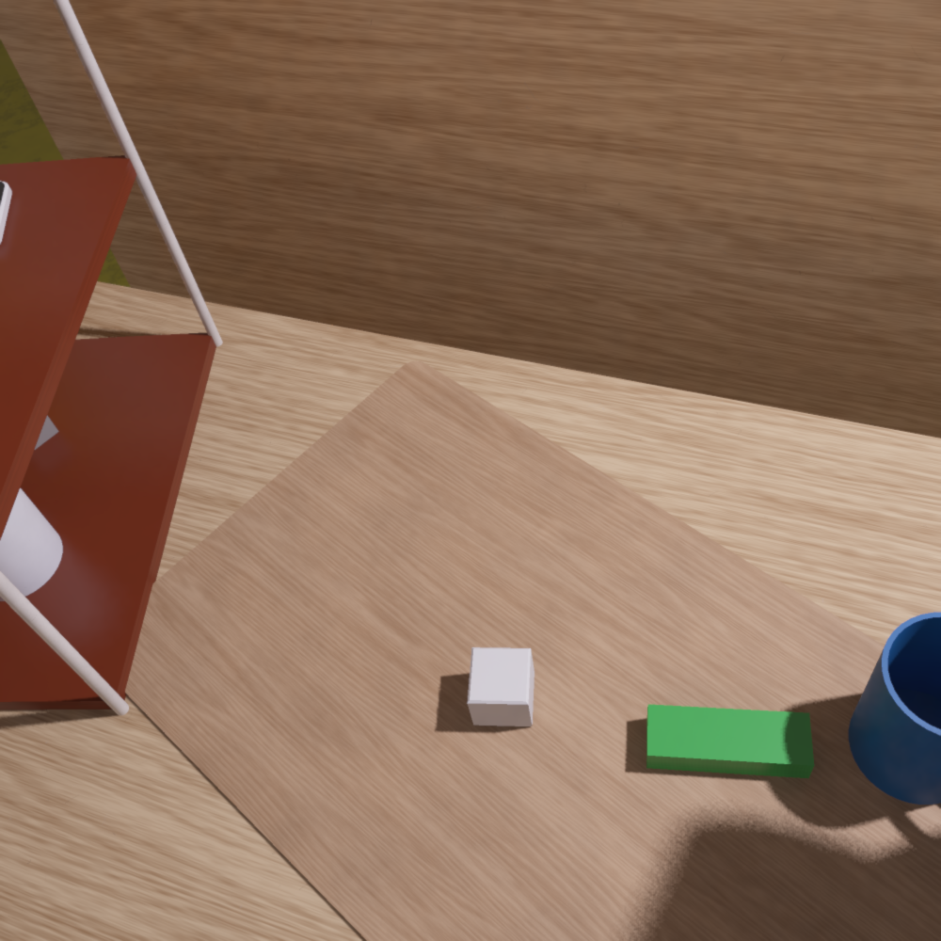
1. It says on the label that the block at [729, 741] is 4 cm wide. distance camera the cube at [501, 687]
66.8 cm
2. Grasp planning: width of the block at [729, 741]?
4 cm
